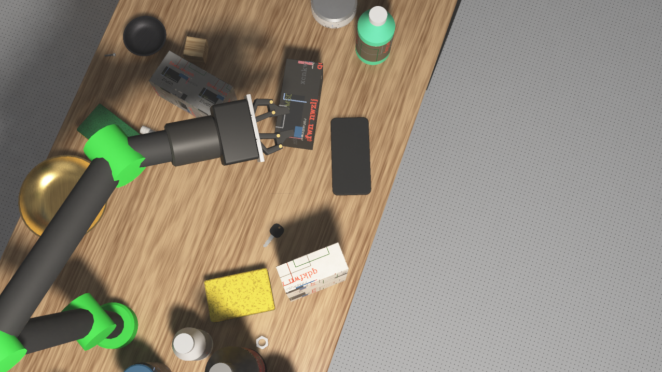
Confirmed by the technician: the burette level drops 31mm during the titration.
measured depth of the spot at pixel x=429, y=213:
2060mm
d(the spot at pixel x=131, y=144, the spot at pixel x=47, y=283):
206mm
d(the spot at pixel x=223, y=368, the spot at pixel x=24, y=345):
245mm
